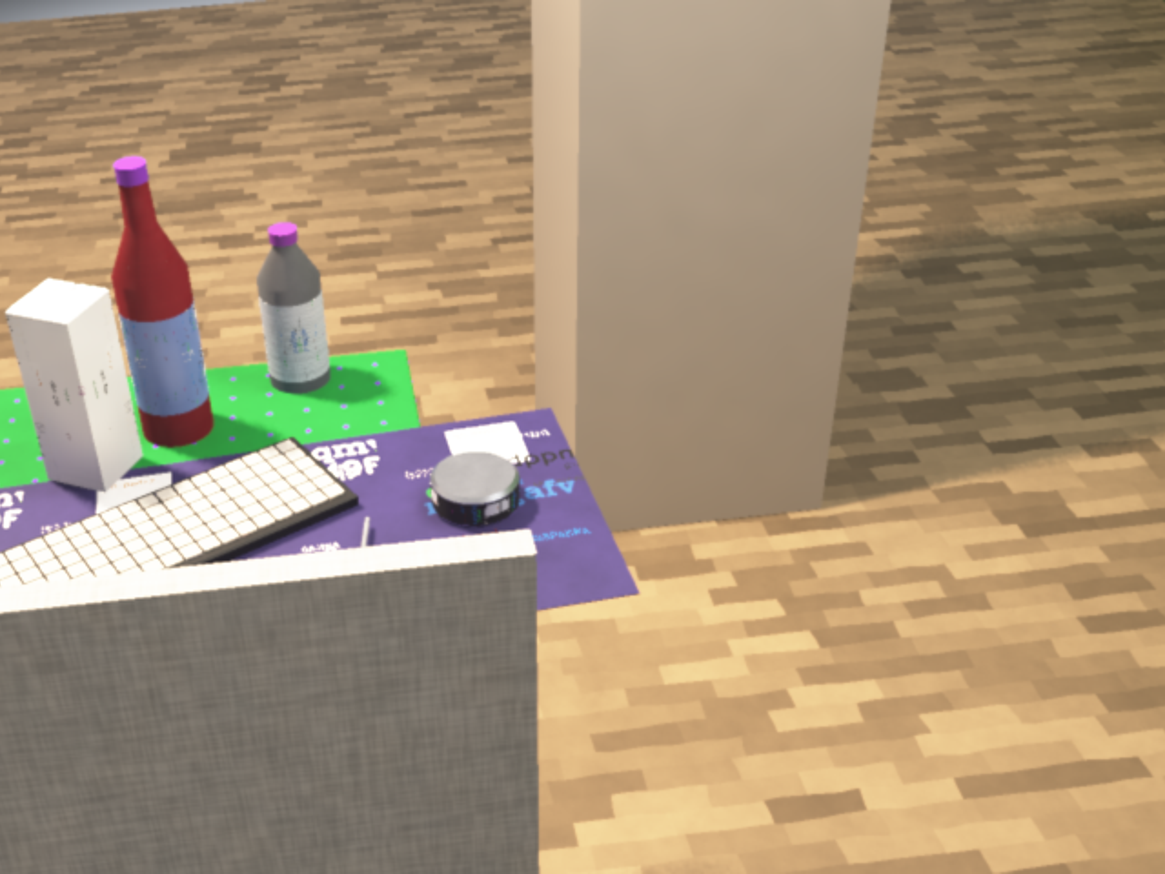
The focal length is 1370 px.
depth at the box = 1.3 meters
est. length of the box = 0.21 meters
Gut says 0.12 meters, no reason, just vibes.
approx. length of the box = 0.21 meters
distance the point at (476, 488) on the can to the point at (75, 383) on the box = 0.39 meters
